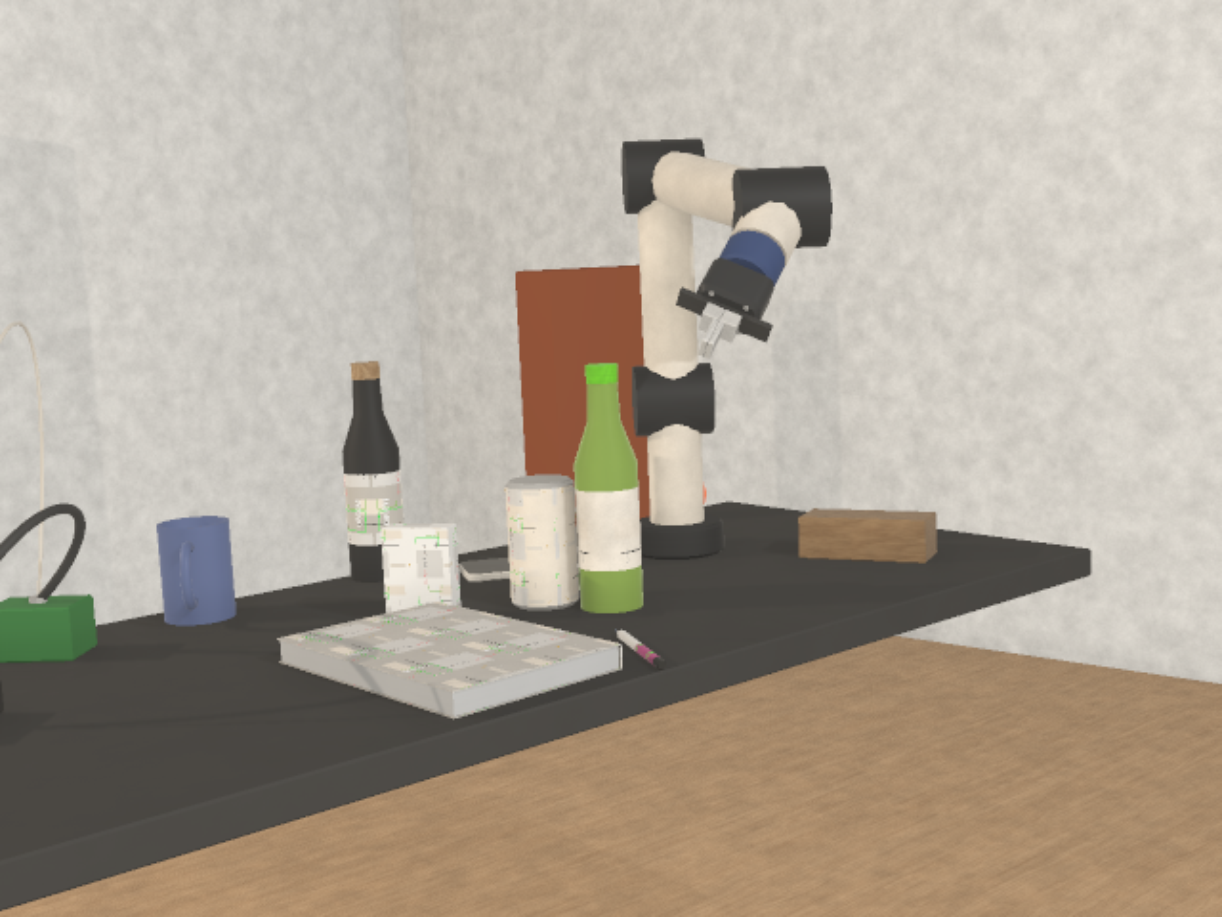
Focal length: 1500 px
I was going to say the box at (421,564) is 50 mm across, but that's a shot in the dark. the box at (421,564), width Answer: About 70 mm.
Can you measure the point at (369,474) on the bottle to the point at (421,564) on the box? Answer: They're about 214 mm apart.
